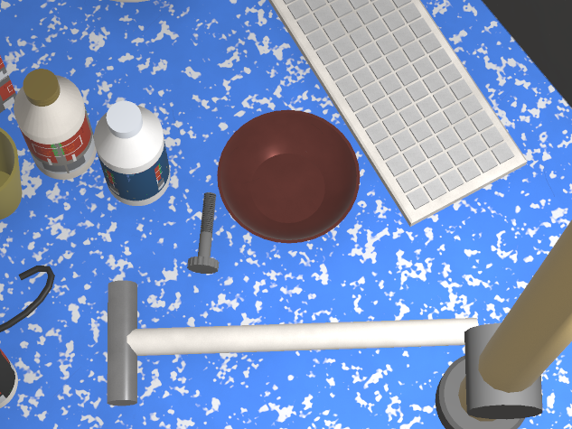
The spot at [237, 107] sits 1304mm from the camera.
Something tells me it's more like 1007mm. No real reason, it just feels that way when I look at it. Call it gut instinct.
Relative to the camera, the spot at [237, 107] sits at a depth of 1304mm.
